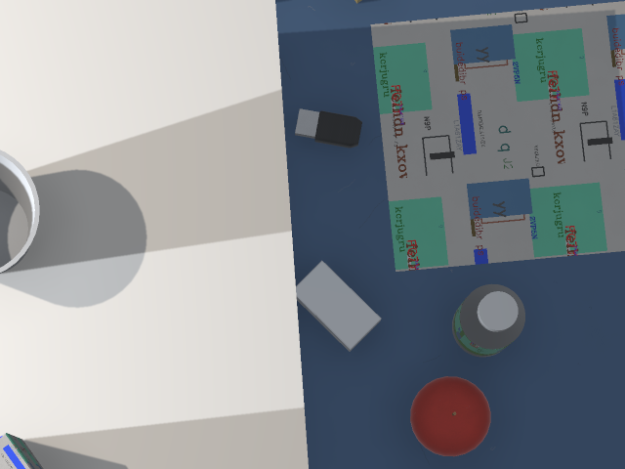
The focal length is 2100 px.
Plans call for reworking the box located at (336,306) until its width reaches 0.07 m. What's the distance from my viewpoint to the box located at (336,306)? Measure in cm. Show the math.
Actual size ≈ 3.7 cm
Edge pixels: (320, 322), (352, 289)
Apparent size = √((352 − 320)² + (322 − 289)²) = 46 px
Depth = focal length × actual size ÷ apparent size = 2100 × 3.7 ÷ 46 = 168.9 cm
